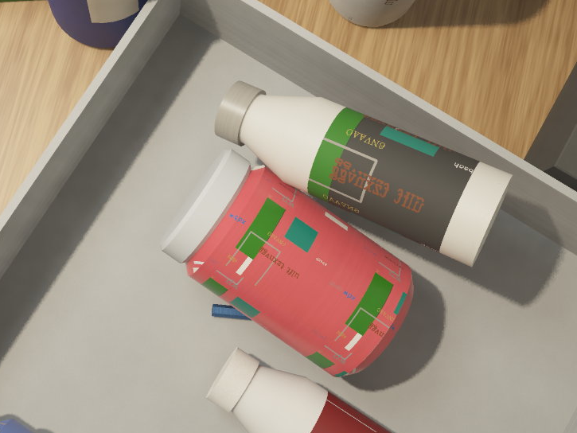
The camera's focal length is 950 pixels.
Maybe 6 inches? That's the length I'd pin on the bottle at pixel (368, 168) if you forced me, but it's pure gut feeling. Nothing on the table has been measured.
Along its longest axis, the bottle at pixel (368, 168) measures 5 inches.
